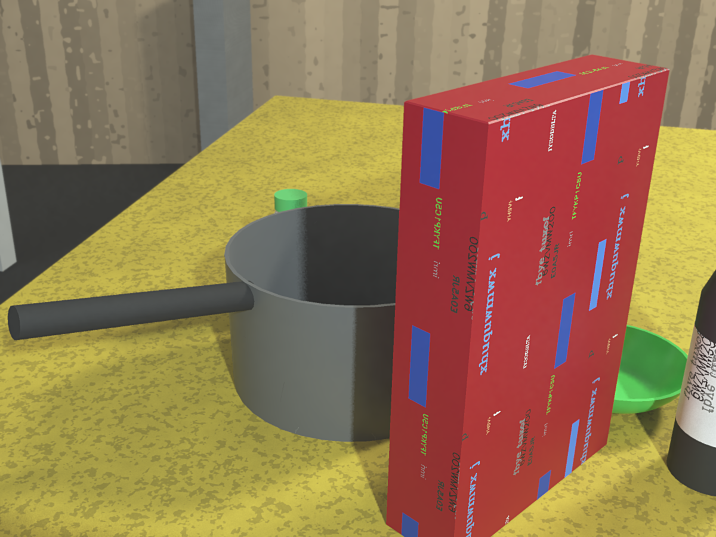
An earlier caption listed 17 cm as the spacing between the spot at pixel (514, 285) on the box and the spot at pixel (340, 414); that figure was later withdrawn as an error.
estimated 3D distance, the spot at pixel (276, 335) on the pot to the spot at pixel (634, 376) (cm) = 31.4
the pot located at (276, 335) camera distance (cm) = 64.5
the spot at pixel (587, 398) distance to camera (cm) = 61.9
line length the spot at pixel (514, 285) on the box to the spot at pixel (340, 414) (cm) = 21.2
